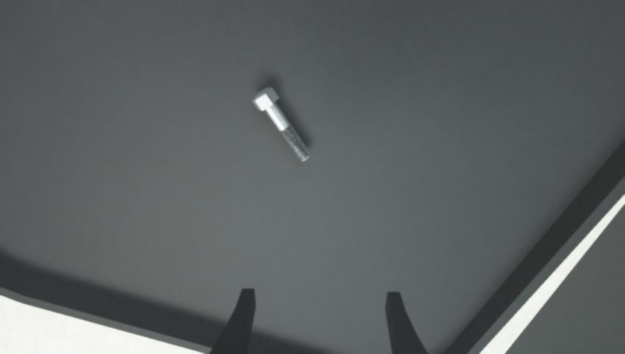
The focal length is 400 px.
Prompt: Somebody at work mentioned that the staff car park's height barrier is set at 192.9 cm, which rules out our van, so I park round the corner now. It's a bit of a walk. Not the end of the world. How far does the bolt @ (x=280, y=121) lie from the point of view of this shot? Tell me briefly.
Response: Looks like 14.7 cm.

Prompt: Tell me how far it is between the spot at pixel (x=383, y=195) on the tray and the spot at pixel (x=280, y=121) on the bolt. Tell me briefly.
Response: Close to 5.4 cm.

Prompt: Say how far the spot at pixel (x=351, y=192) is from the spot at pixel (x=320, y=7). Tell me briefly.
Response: About 7.3 cm.

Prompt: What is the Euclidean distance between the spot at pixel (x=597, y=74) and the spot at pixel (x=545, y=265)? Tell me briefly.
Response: I get 7.8 cm.

